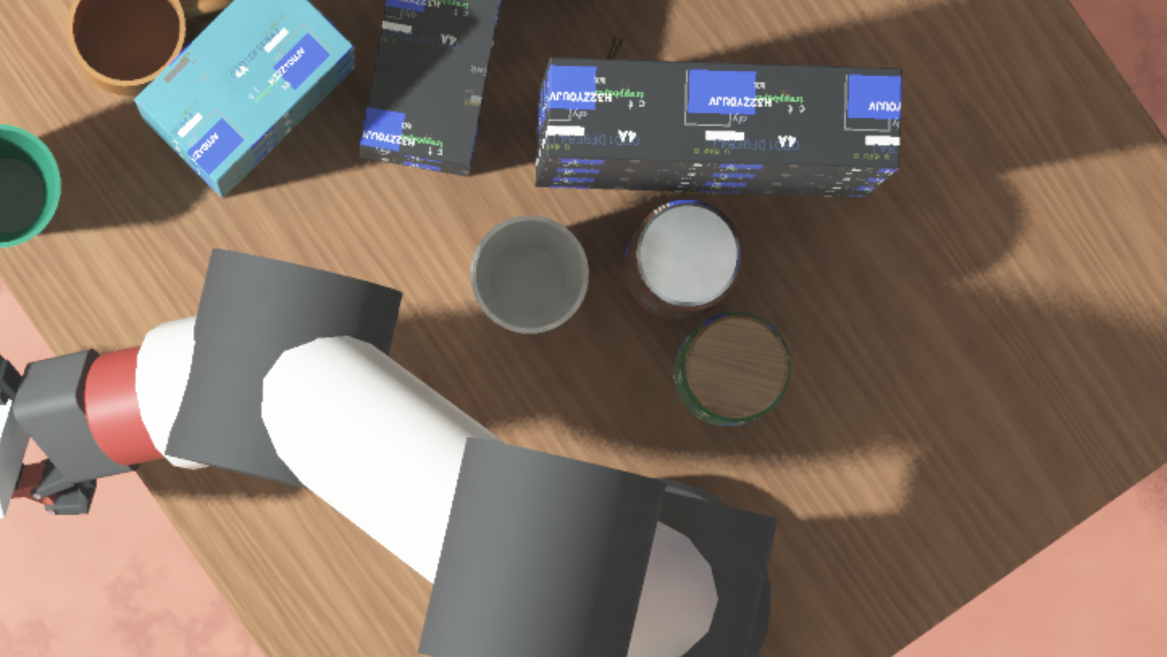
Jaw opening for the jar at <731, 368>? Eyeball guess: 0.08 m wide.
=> 0.07 m.
